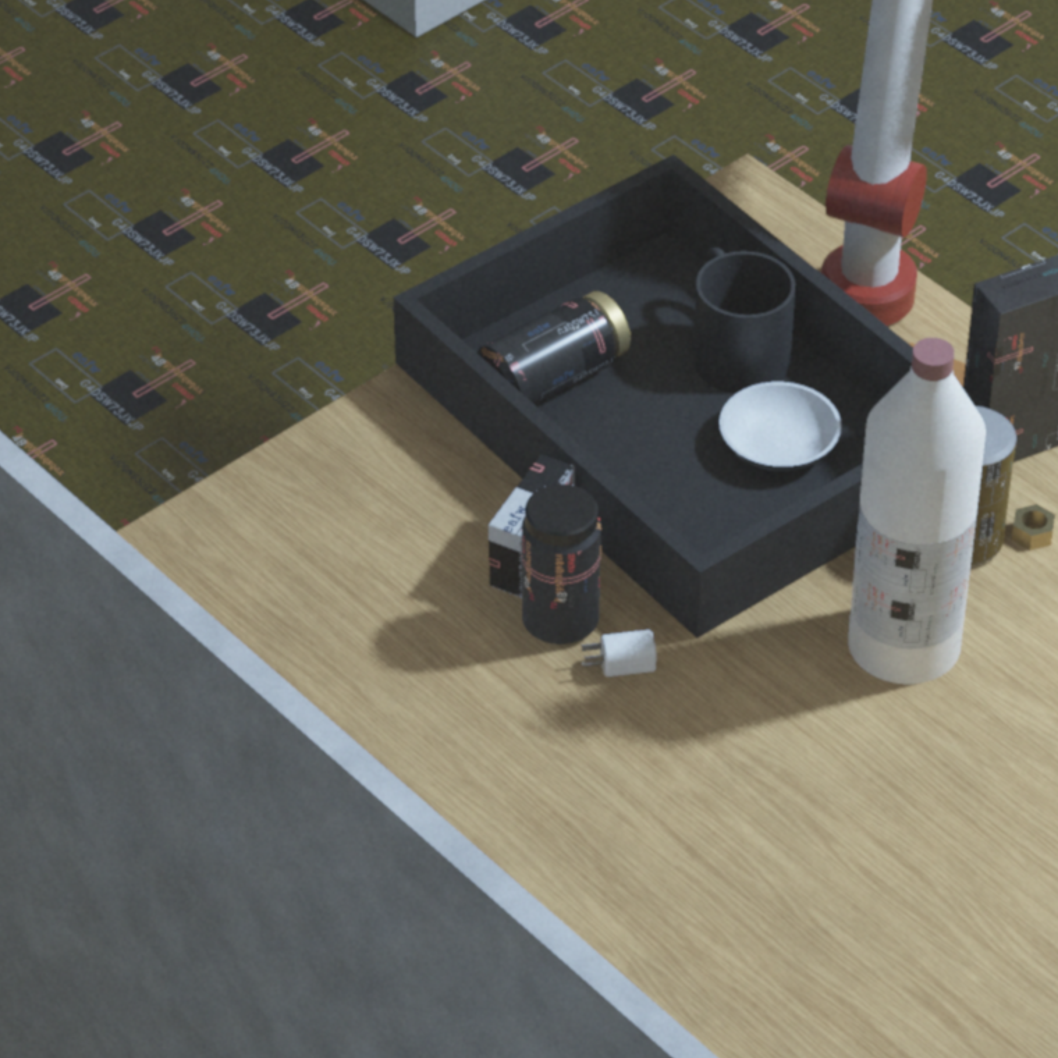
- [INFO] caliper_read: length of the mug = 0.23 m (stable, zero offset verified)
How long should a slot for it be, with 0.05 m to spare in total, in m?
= 0.28
